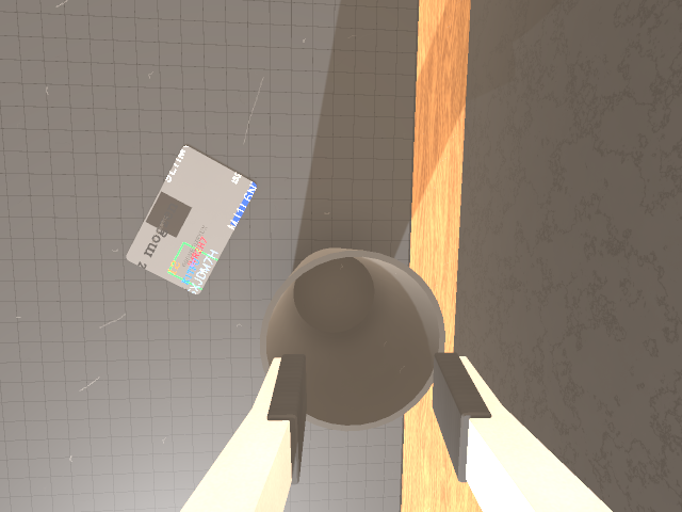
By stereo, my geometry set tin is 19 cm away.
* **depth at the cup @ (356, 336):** 34 cm
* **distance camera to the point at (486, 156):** 113 cm
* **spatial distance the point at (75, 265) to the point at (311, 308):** 16 cm
